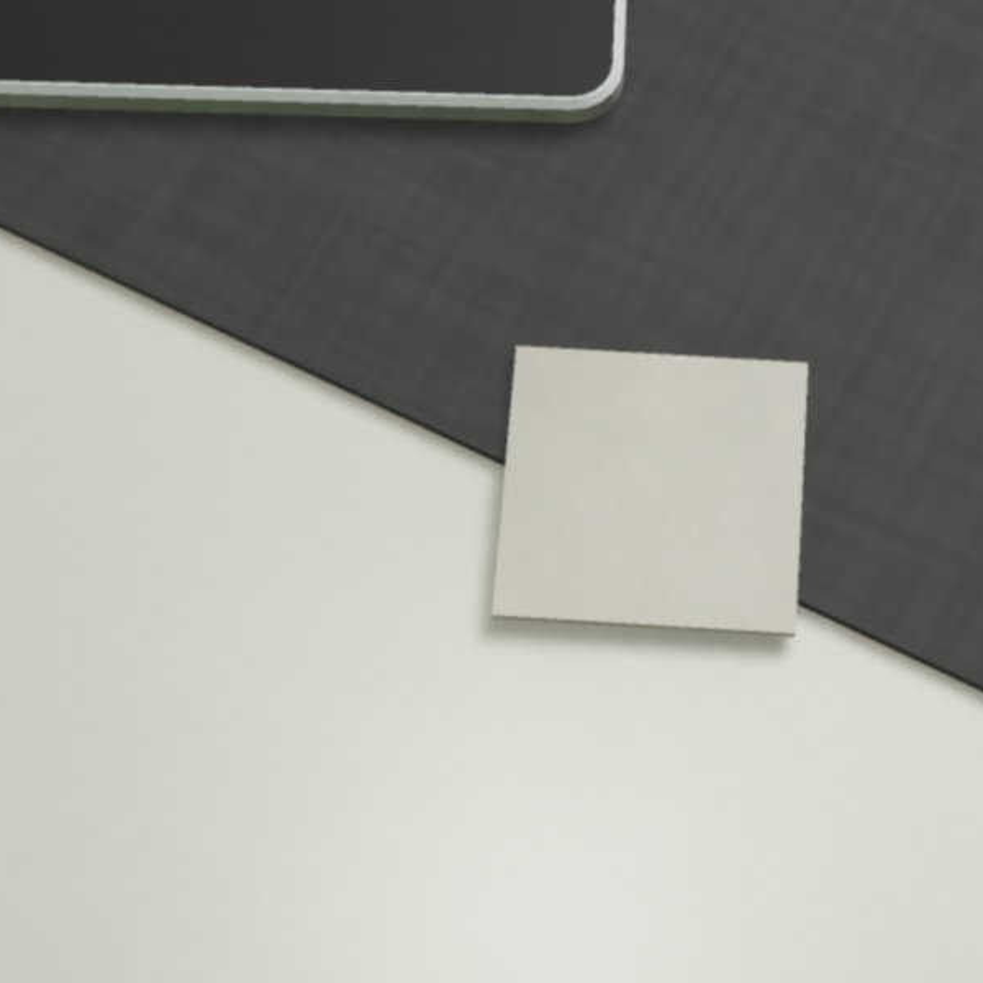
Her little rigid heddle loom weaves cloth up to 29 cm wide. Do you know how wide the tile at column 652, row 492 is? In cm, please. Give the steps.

Distance from the camera ~ 58.9 cm
Edge pixels: (504, 482), (800, 500)
Size in pixels = sqrt((800 - 504)**2 + (500 - 482)**2) = 297 px
Focal length ~ 3100 px
Real size = distance from the camera * size in pixels / focal length = 58.9 * 297 / 3100 = 5.6 cm
